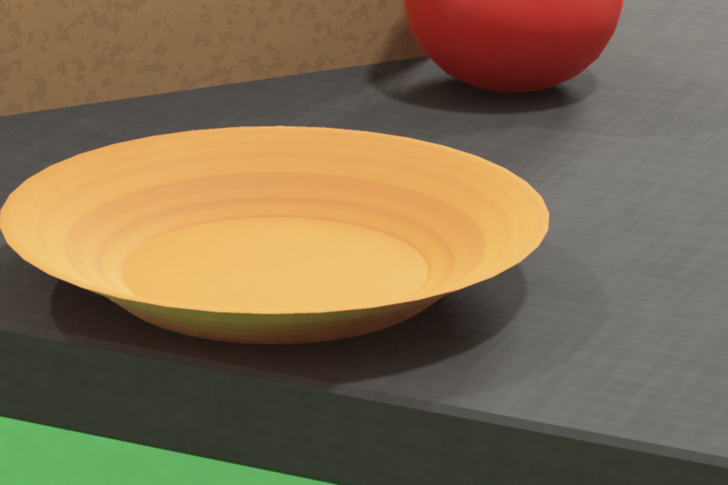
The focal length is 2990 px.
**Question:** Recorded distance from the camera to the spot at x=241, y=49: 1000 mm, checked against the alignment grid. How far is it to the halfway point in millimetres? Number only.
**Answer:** 500

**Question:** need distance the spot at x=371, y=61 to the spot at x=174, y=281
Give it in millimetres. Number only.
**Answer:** 224

